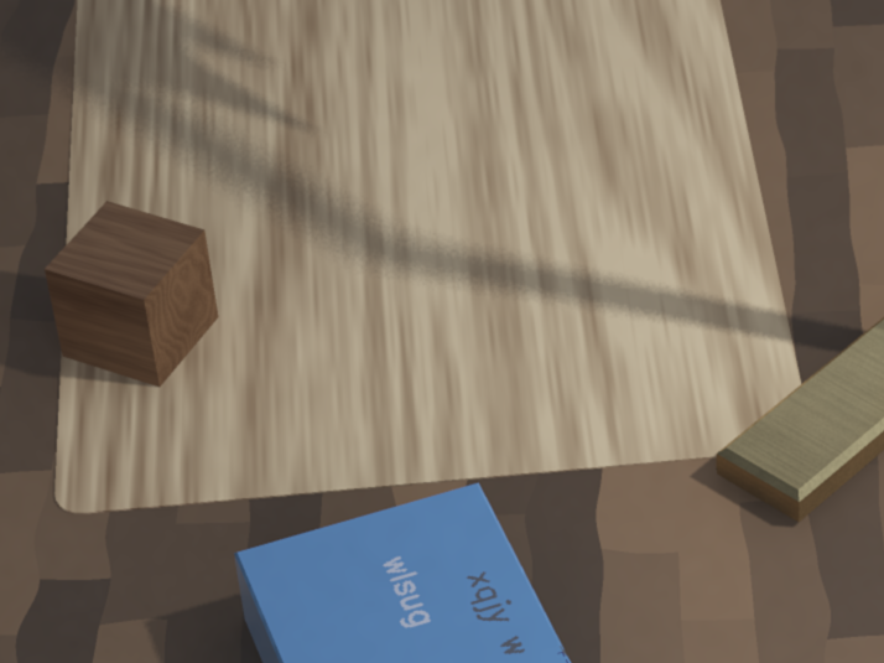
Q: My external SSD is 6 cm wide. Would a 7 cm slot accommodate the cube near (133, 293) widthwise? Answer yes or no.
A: yes
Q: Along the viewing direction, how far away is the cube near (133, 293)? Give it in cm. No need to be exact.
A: 87 cm
